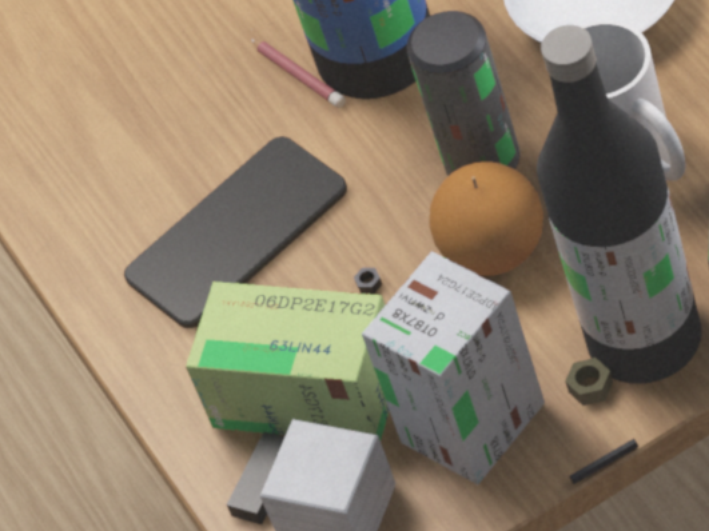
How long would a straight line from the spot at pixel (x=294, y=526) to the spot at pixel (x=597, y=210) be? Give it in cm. 29 centimeters
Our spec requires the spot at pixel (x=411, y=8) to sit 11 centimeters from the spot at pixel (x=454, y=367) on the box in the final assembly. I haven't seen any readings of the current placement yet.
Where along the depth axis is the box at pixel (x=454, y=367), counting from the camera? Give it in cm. 227 centimeters
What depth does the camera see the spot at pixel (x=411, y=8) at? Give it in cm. 252 centimeters
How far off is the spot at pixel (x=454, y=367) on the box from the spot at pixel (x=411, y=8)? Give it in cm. 35 centimeters
